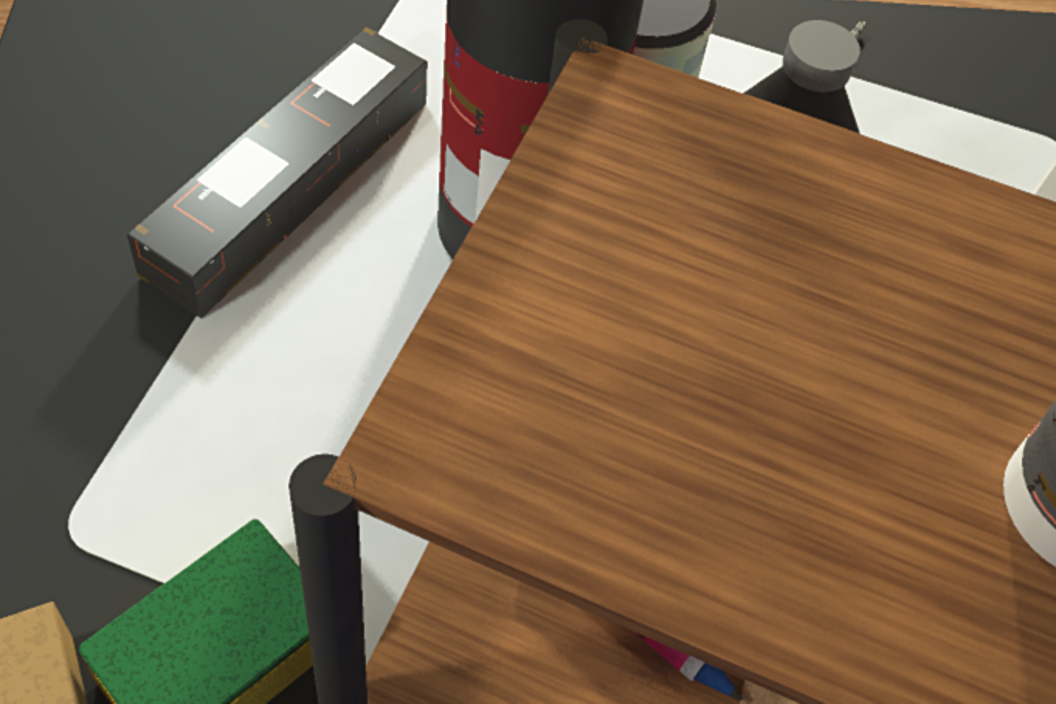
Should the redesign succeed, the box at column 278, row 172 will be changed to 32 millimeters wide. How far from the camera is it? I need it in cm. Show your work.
Physical size ≈ 5.4 cm
Edges: (247, 131), (318, 205)
Apparent size = √((318 - 247)² + (205 - 131)²) = 103 px
Focal length ≈ 1320 px
Distance = focal length × physical size / apparent size = 1320 × 5.4 / 103 = 69.2 cm
